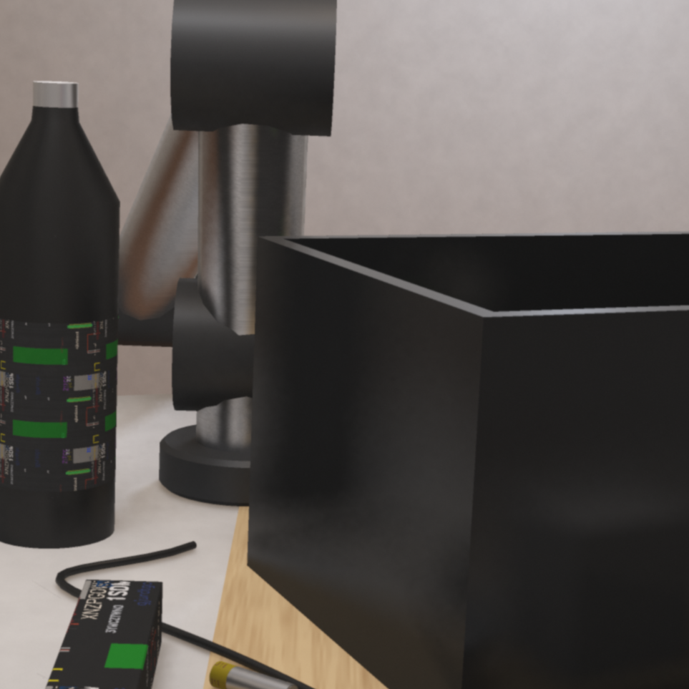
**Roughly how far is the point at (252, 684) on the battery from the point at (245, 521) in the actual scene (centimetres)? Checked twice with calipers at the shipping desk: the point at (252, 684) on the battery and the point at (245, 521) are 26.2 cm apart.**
Straight line: 26.2 cm.

